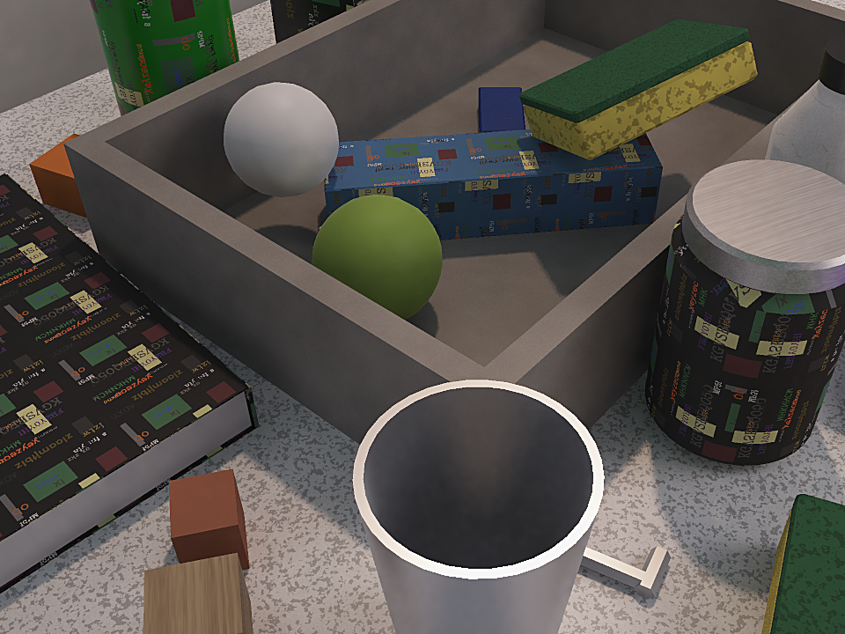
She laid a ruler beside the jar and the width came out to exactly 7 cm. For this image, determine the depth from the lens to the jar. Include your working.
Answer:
True size ≈ 7.0 cm (given)
Opposite edges: (664, 279), (844, 343)
Size in the image = √((844 − 664)² + (343 − 279)²) = 191 px
Focal length ≈ 980 px
Distance from the camera = focal length × true size / size in the image = 980 × 7.0 / 191 = 35.9 cm
